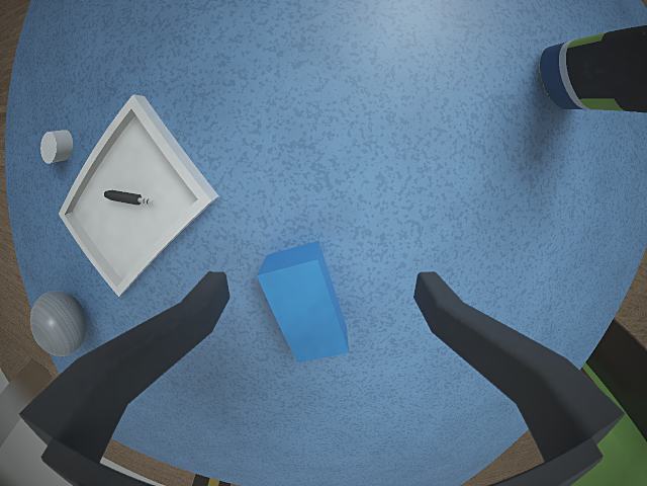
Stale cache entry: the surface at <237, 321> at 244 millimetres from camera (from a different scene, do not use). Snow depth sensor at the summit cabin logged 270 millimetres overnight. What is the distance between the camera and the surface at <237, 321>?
Maybe 216 millimetres.

